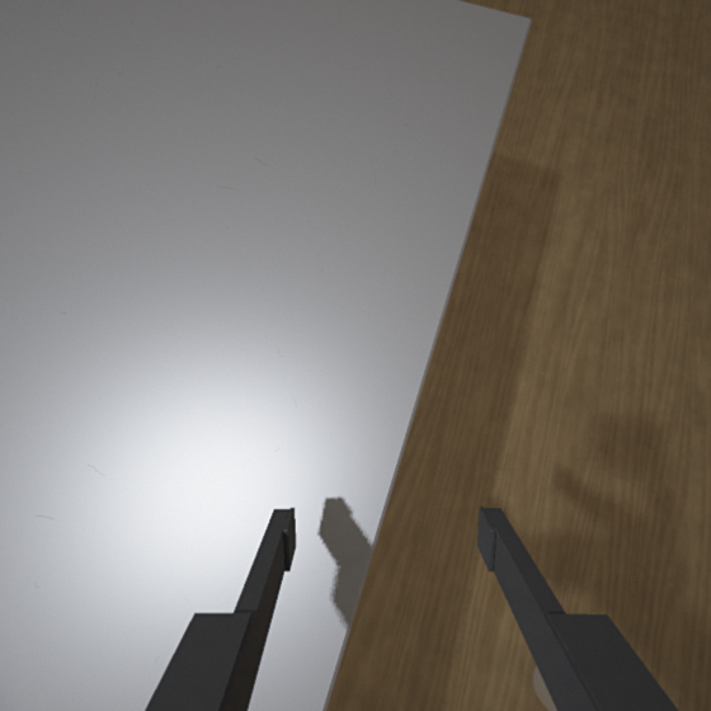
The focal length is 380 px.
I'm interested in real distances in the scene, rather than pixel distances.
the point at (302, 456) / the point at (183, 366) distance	9.3 centimeters
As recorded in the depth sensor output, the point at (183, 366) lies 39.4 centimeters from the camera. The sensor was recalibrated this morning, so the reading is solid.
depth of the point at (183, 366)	39.4 centimeters
